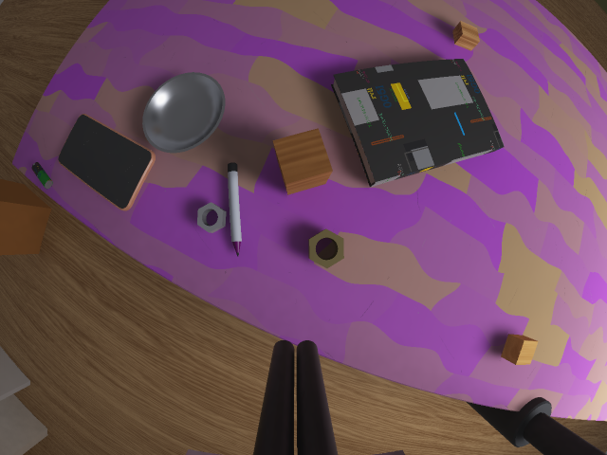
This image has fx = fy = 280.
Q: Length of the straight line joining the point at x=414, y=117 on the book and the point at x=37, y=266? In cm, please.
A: 171.9 cm.
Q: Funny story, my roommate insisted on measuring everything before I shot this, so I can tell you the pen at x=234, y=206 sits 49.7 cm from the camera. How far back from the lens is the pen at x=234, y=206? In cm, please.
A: 49.7 cm.
